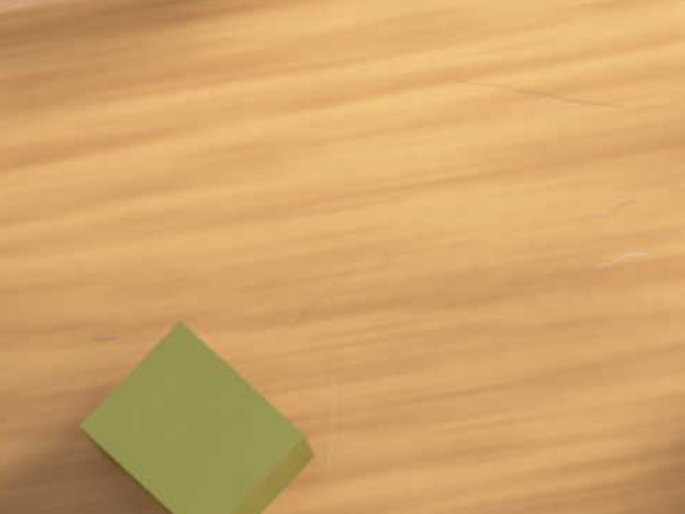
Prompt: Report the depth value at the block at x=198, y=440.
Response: It's roughly 104.1 cm from the lens.

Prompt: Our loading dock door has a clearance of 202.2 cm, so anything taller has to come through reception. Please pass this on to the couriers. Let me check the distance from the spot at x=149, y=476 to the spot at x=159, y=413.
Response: It comes to 1.6 cm.

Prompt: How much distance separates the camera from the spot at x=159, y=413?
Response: The depth is 104.3 cm.

